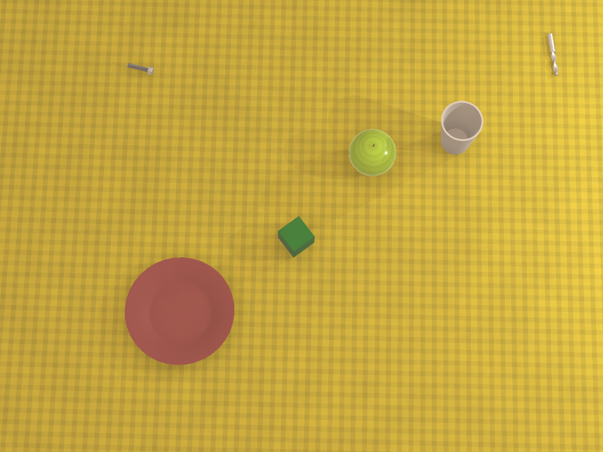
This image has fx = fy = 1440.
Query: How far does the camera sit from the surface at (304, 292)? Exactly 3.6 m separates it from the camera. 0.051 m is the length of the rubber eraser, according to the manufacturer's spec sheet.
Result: It's 3.6 m away.
